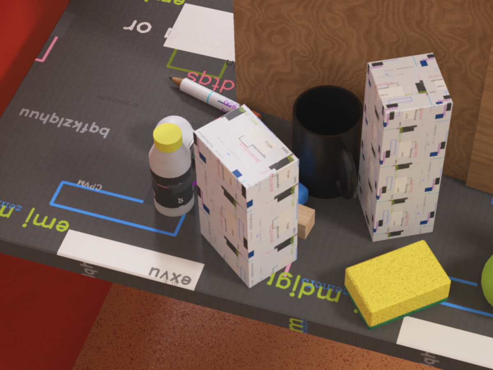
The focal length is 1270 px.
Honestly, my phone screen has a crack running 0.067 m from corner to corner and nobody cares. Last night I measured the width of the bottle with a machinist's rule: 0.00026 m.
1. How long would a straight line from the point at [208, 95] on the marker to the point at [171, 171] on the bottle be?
0.18 m.
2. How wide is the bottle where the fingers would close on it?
0.00026 m can't be right. It looks like about 0.04 m.
